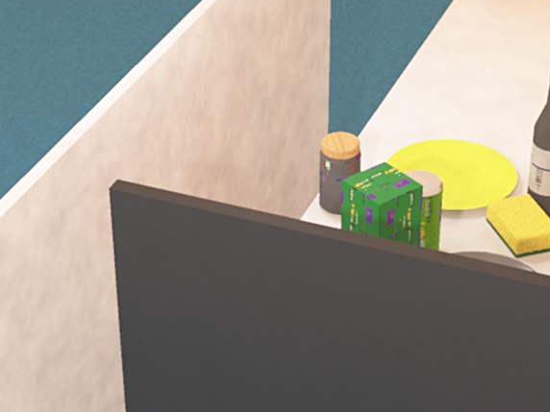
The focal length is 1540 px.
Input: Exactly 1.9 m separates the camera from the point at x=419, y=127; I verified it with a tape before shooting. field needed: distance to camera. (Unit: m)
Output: The stated value is 1.9 m.
